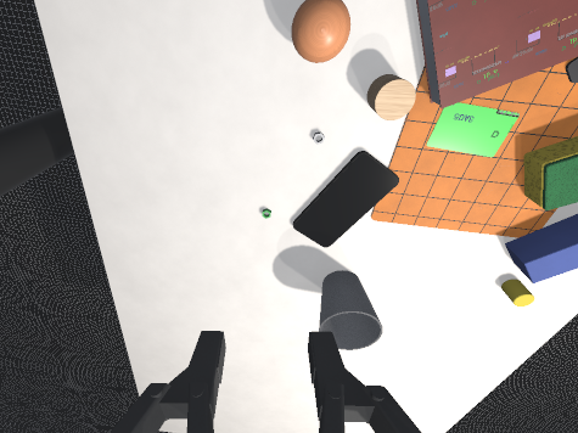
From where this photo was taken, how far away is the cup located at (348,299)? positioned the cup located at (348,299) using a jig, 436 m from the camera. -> It looks closer to 436 mm, so I'd double-check that 436 m.
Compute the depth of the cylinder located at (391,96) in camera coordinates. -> ~320 mm
